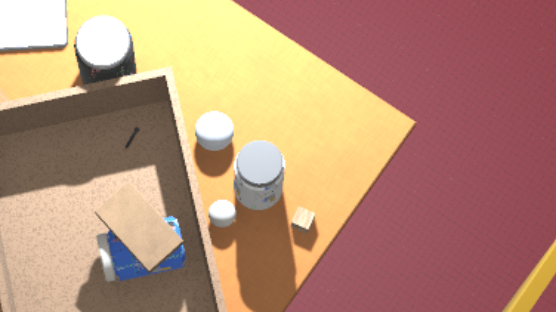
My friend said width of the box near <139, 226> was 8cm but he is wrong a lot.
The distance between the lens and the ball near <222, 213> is 270cm.
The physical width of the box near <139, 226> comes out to 6cm.
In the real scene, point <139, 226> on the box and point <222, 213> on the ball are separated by 14cm, point to point.
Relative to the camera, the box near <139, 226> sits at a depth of 263cm.
